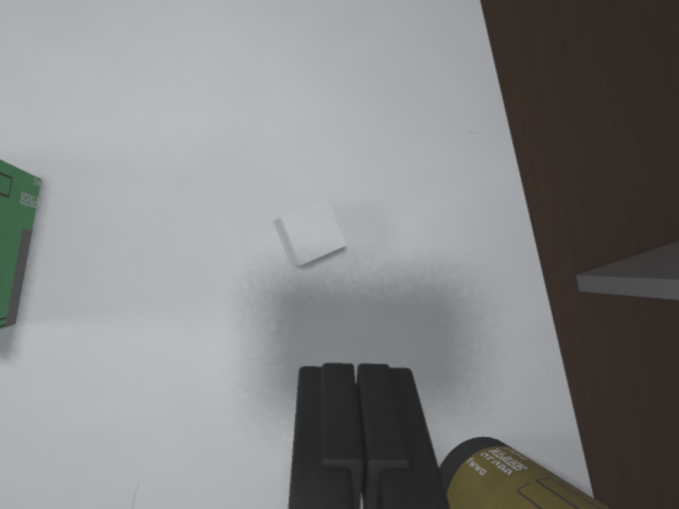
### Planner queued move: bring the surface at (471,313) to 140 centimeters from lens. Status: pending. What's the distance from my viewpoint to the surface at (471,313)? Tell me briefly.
28 centimeters or so.

